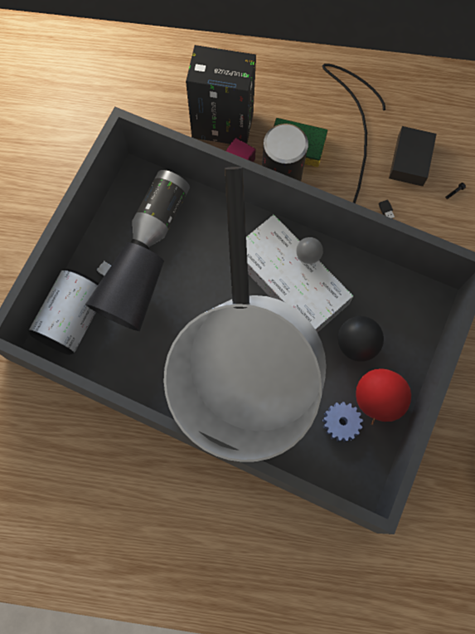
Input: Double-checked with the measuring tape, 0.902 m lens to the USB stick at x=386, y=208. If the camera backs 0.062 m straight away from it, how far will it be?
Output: Going by the figure you gave, it's 0.964 m.
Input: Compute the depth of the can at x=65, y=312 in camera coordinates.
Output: 0.812 m.
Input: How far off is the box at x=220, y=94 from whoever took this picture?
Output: That's 0.823 m.
